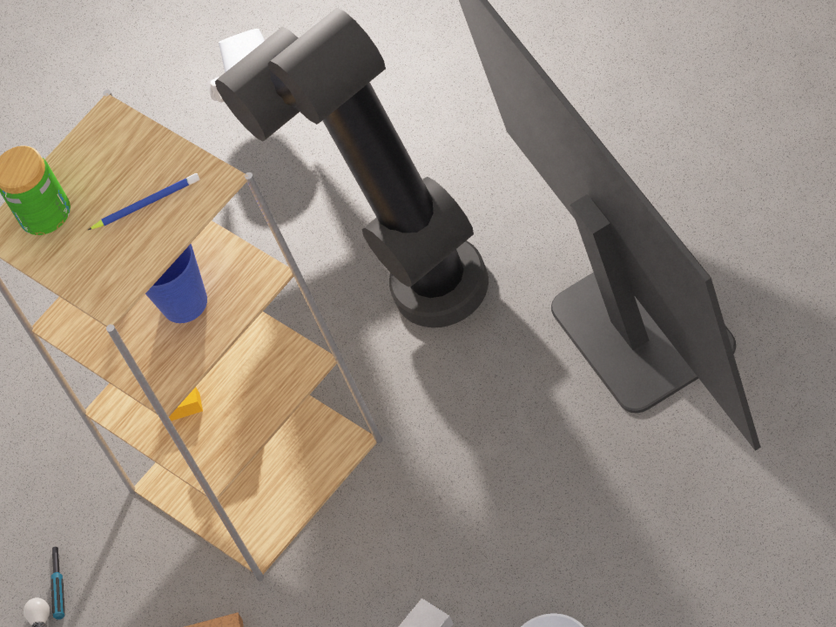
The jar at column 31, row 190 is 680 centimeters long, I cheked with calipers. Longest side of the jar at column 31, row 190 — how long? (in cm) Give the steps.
680 centimeters can't be right, so I'll go by the picture.
Distance from the camera ≈ 343.0 cm
Endpoints: (7, 151), (54, 229)
Size in the image = sqrt((54 - 7)^2 + (229 - 151)^2) = 91 px
Focal length ≈ 3020 px
Real size = distance from the camera * size in the image / focal length = 343.0 * 91 / 3020 = 10.3 cm
